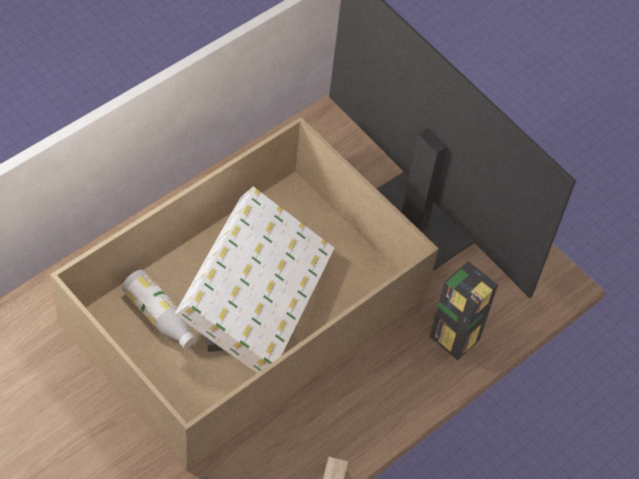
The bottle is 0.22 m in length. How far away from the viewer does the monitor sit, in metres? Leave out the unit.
3.24
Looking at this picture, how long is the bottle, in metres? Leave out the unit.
0.22
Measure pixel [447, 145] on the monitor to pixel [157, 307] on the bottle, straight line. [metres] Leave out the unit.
0.76
